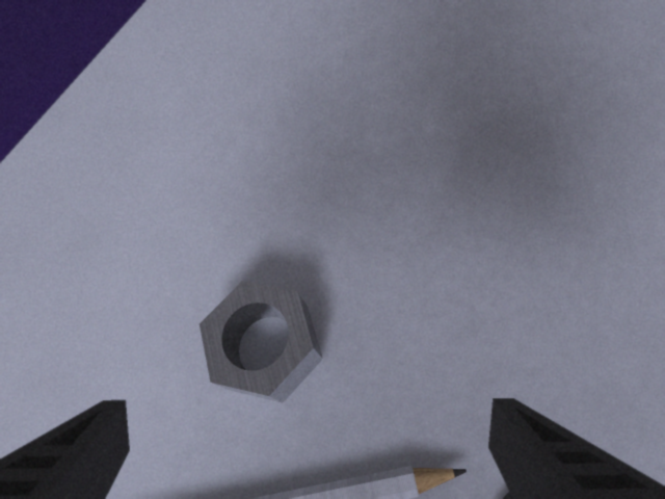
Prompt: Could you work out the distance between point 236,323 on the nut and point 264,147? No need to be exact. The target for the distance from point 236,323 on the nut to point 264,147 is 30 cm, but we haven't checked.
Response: 9 cm

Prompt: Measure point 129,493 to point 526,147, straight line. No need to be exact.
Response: 21 cm

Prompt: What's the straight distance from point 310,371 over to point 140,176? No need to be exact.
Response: 13 cm

